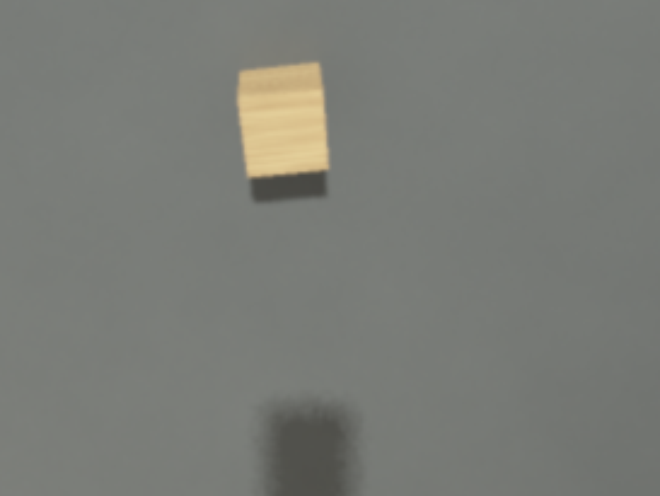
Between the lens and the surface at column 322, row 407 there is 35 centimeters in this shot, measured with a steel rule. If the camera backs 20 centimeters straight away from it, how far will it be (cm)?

55 centimeters

